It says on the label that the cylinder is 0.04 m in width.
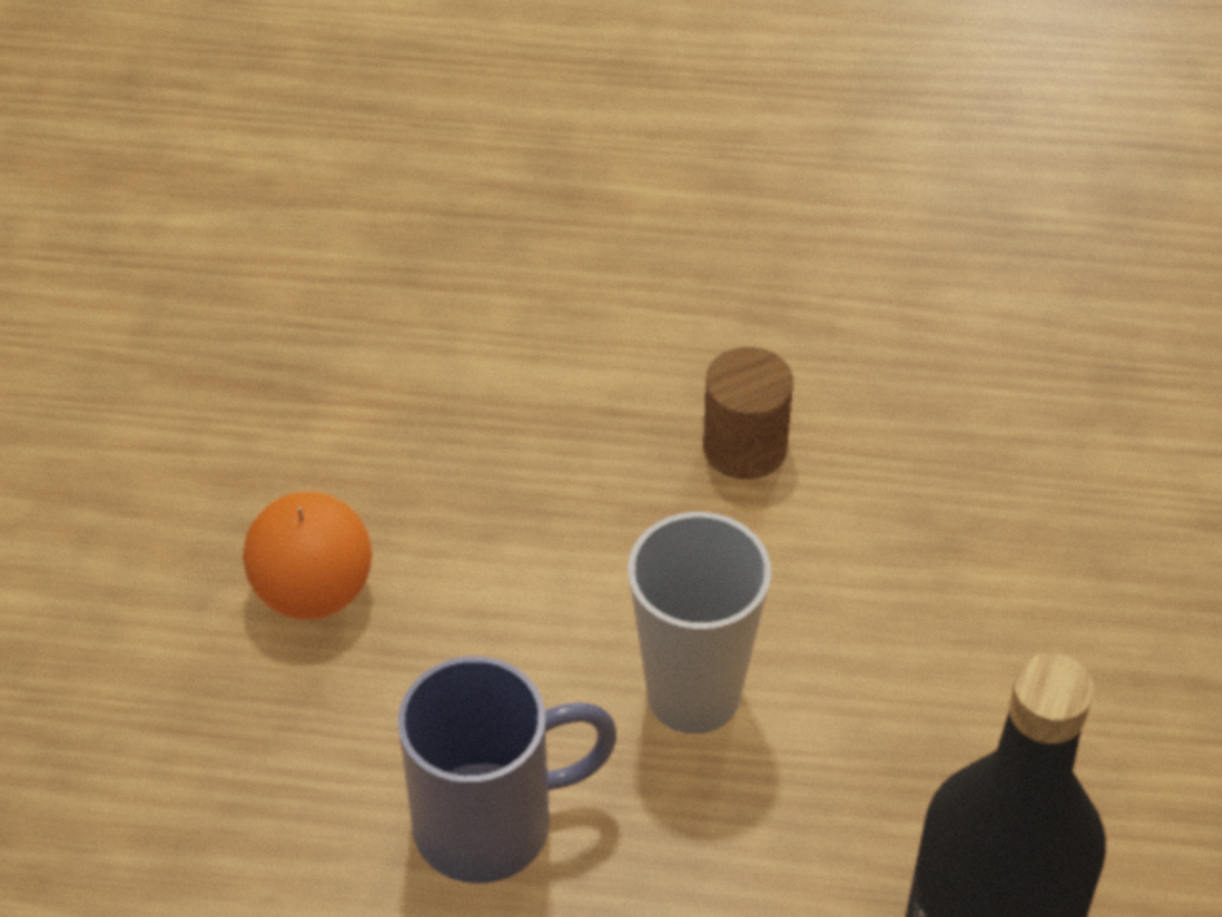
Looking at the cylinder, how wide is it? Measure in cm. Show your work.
Real size ≈ 4.0 cm (given)
So the width is 4.0 cm.
